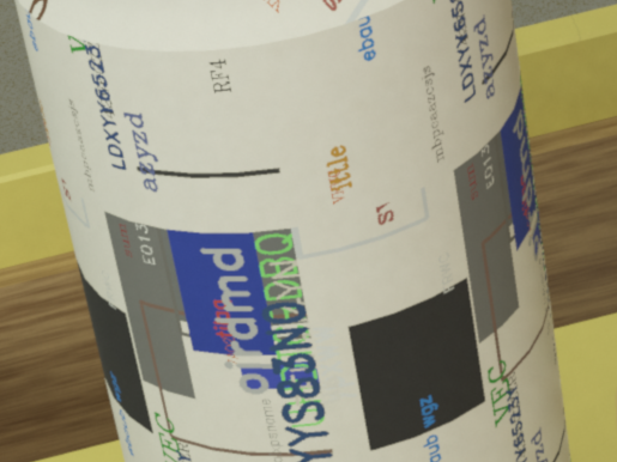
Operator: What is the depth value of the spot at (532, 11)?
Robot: about 2840 mm
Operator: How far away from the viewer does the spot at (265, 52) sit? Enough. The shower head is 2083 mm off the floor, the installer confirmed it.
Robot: about 321 mm
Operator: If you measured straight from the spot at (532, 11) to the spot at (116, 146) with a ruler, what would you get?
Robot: about 2528 mm
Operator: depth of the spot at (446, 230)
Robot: about 343 mm
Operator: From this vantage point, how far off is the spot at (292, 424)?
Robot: about 351 mm
